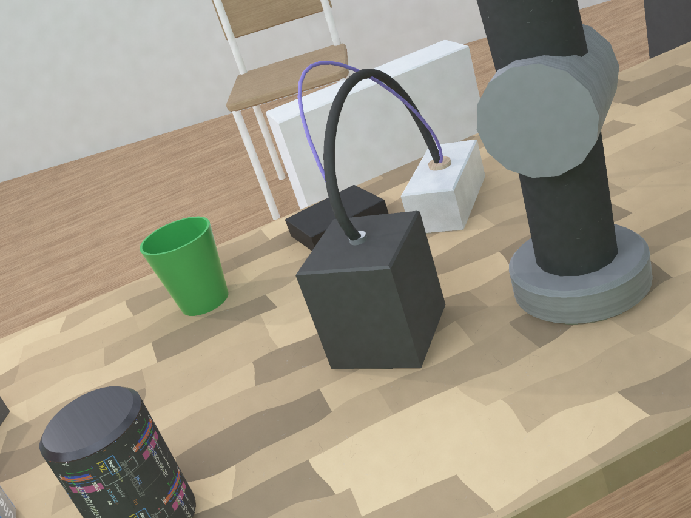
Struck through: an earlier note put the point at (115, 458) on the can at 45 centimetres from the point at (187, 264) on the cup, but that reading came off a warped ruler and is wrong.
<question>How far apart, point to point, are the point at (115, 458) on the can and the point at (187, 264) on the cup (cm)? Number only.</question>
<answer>32</answer>
